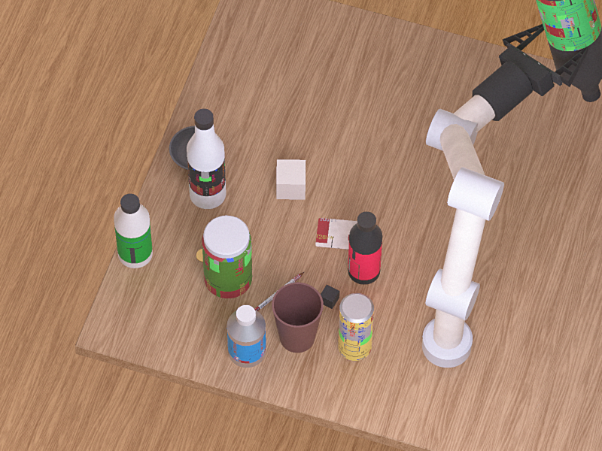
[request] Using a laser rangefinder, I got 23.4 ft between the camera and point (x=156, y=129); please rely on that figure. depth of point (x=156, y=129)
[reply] 23.4 ft
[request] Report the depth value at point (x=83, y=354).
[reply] 18.2 ft
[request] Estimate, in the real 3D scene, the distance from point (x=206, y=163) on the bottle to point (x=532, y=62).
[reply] 2.5 ft
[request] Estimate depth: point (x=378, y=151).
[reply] 19 ft
